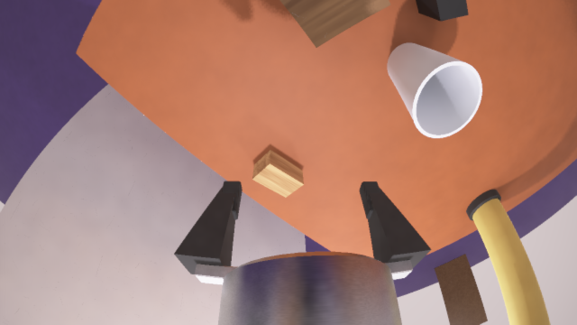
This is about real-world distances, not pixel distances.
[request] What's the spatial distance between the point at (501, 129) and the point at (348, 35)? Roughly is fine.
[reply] about 30 centimetres
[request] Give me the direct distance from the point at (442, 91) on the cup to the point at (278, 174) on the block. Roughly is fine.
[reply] about 20 centimetres
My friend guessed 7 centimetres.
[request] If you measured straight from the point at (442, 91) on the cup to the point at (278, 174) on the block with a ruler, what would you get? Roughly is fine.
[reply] about 20 centimetres
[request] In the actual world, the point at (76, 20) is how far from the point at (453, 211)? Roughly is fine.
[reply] about 147 centimetres
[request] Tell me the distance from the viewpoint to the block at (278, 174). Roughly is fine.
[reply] about 28 centimetres
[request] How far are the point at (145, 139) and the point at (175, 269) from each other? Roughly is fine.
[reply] about 31 centimetres
